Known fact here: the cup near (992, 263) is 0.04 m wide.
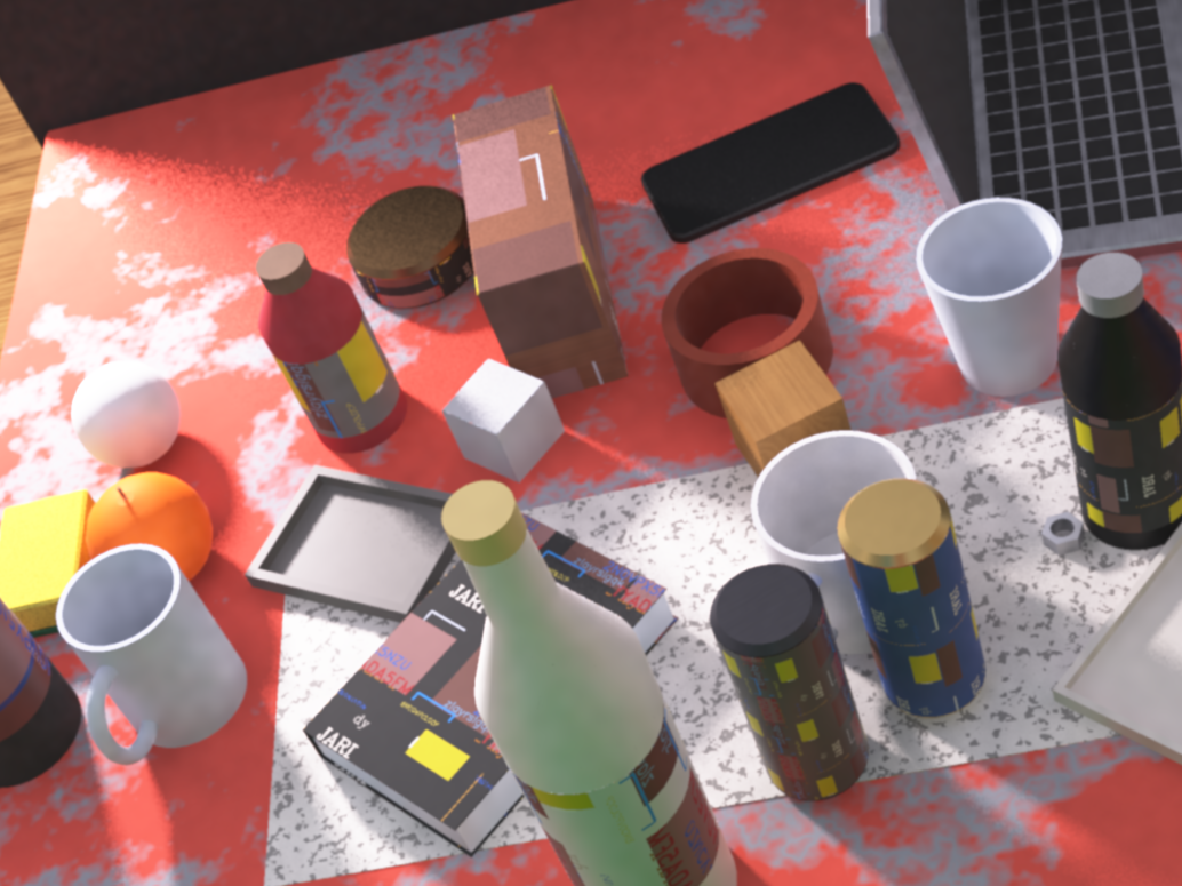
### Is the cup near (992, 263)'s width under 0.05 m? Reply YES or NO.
YES

